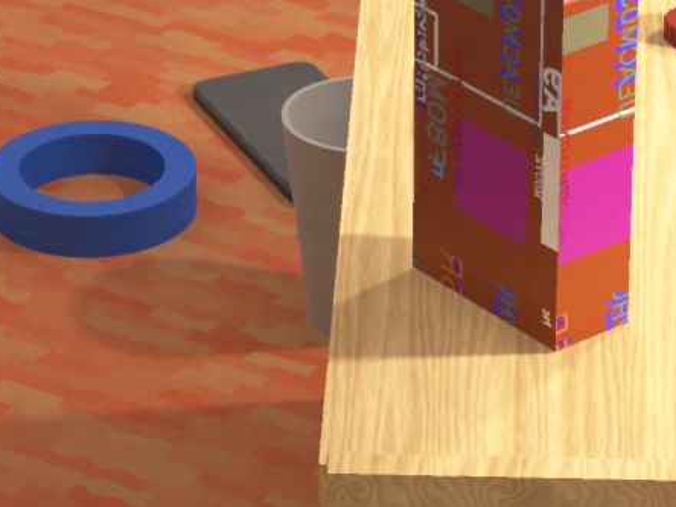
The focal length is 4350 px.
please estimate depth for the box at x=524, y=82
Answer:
5.2 ft
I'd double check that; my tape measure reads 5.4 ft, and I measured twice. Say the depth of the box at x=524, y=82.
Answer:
5.4 ft
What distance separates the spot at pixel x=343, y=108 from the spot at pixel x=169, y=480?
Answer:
0.8 ft
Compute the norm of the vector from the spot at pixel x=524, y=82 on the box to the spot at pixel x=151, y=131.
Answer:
2.4 ft
